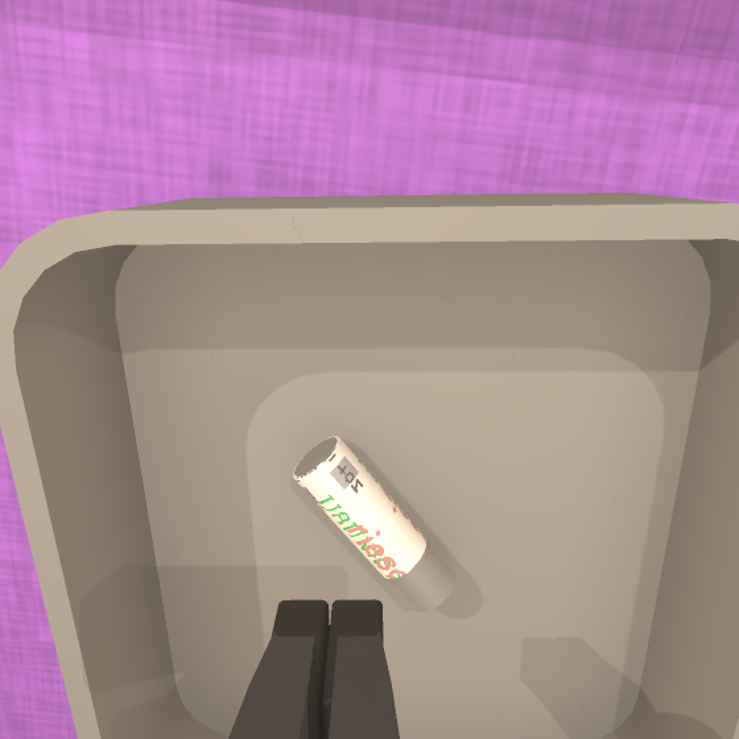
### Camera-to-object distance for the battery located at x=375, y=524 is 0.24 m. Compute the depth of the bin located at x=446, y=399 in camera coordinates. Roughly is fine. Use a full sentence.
The bin located at x=446, y=399 sits 0.25 m from the camera.

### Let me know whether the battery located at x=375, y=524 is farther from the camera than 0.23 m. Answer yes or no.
yes

